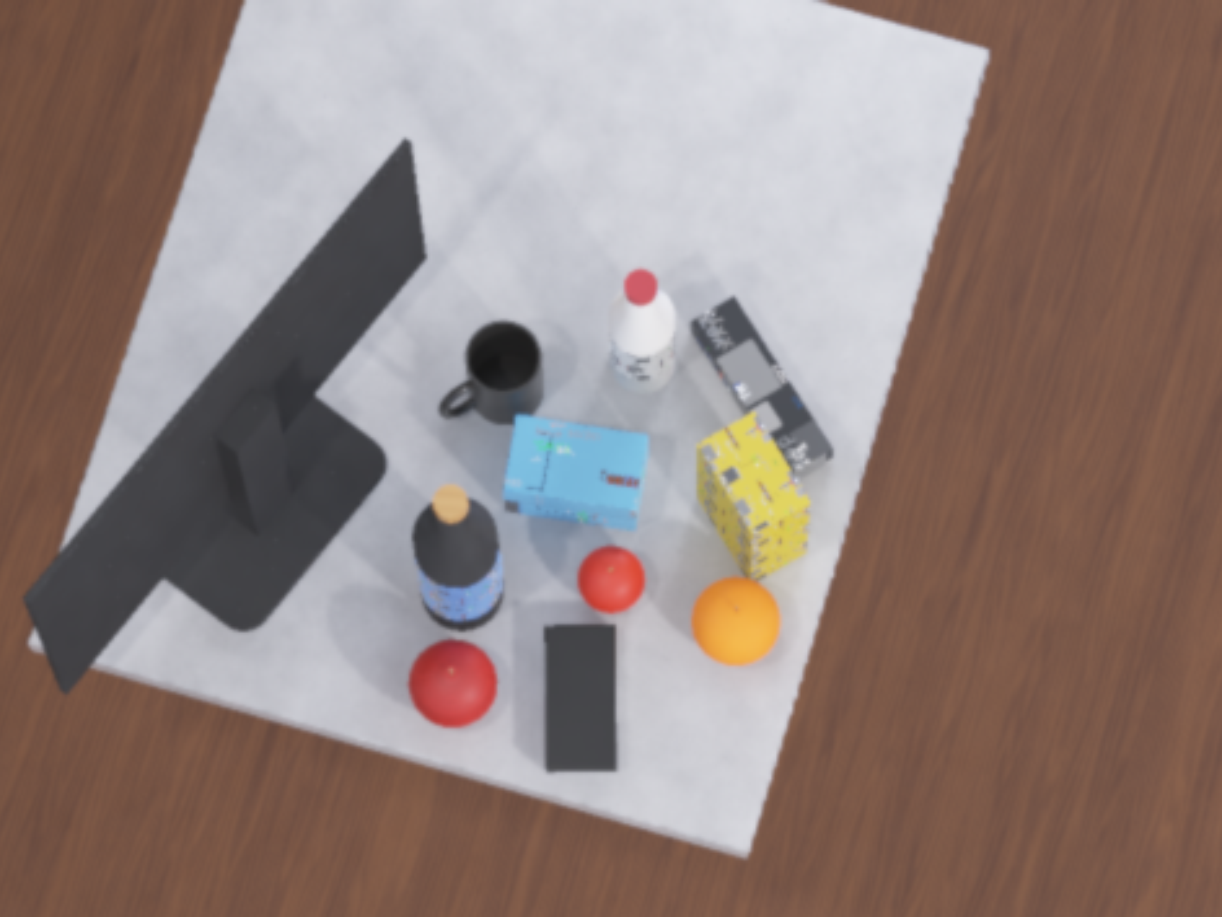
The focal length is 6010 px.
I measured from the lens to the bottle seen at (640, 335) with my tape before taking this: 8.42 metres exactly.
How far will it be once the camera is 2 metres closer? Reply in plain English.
That would be 6.42 metres.

